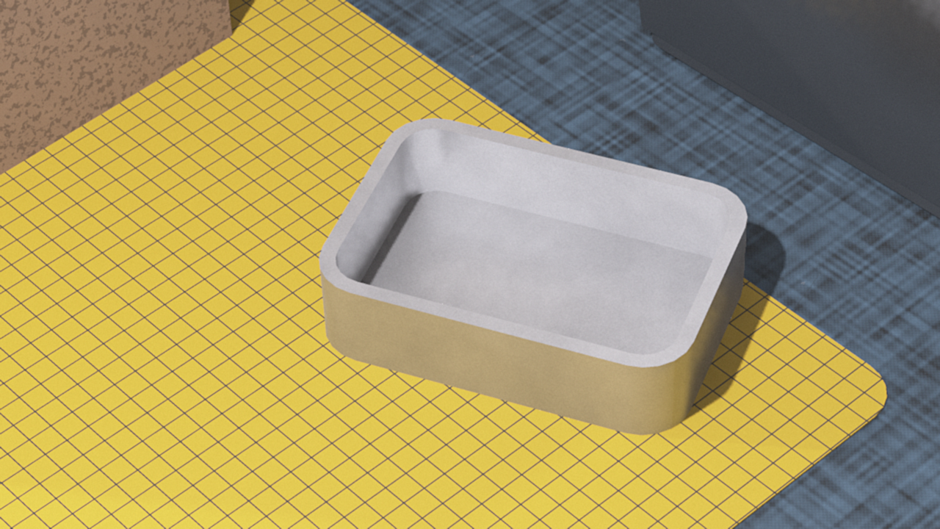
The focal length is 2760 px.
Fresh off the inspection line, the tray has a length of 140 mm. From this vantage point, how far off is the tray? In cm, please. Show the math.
Actual size ≈ 14.0 cm, as given
Edges: (339, 219), (728, 324)
Size in the image = sqrt((728 - 339)^2 + (324 - 219)^2) = 403 px
Distance = focal length * actual size / size in the image = 2760 * 14.0 / 403 = 95.9 cm
